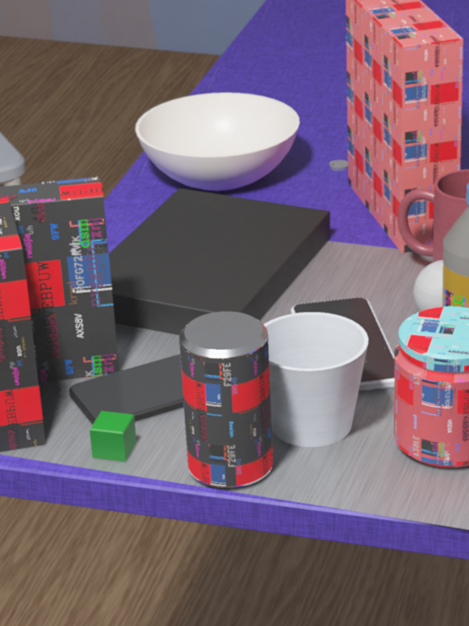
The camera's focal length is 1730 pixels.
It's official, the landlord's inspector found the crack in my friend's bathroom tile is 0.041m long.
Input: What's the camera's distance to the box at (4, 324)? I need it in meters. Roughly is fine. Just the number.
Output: 1.3
